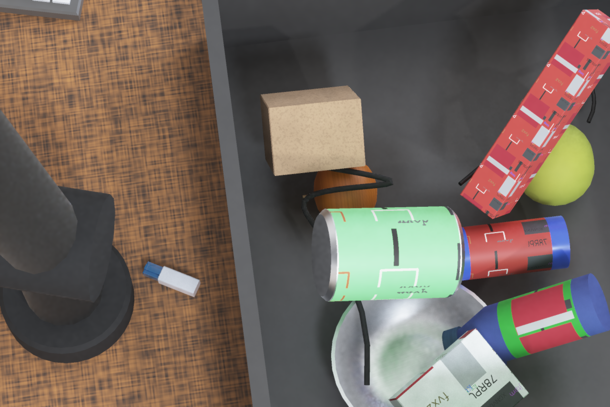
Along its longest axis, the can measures 0.12 metres.
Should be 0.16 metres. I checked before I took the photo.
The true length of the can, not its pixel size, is 0.16 metres.
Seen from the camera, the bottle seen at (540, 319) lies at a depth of 1.79 metres.
